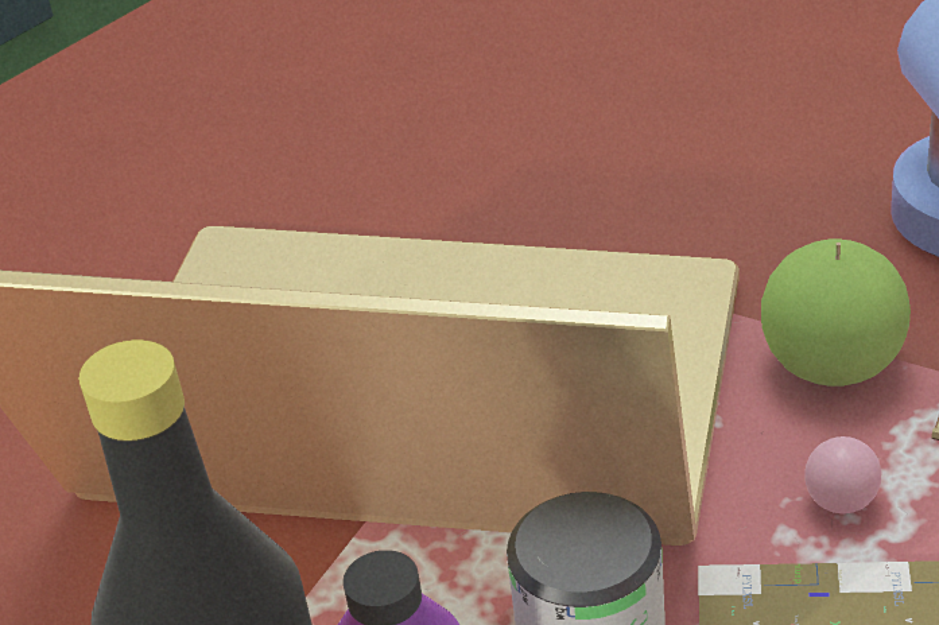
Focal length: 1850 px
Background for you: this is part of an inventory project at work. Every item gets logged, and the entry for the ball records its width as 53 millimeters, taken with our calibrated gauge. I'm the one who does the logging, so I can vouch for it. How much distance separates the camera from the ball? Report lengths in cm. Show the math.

Physical span = 5.3 cm (your figure)
Endpoints: (804, 474), (880, 474)
Apparent span = 880 - 804 = 76 px
Depth = focal length · physical span / apparent span = 1850 · 5.3 / 76 = 129.0 cm
